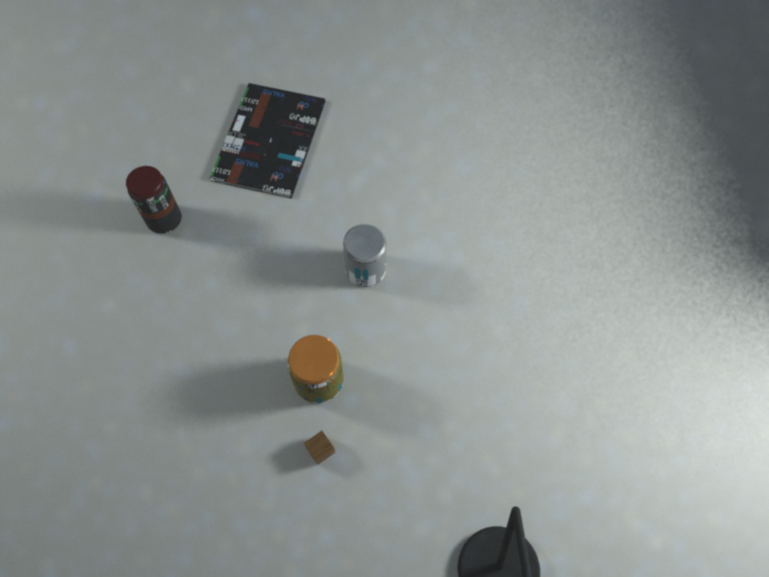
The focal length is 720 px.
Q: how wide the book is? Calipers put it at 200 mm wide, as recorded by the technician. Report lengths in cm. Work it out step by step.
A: Real size ≈ 20.0 cm (as stated)
So the width is 20.0 cm.
